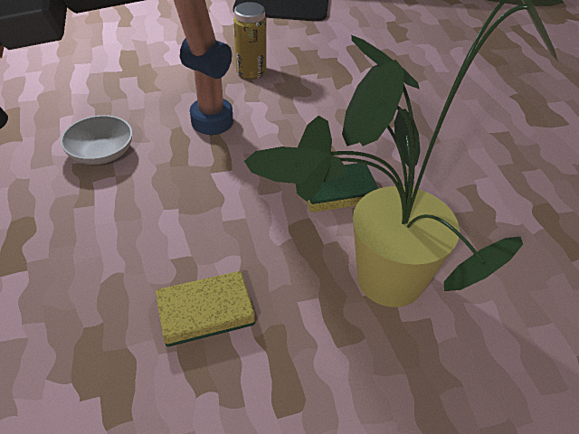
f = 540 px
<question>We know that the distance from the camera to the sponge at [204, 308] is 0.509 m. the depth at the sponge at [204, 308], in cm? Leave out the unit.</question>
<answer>50.9</answer>
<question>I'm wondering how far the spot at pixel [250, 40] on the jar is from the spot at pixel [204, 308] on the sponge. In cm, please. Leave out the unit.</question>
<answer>41.3</answer>
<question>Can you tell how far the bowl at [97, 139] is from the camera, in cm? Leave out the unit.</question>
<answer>69.6</answer>
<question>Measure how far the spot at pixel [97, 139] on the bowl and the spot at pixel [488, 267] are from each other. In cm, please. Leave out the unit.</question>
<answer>51.4</answer>
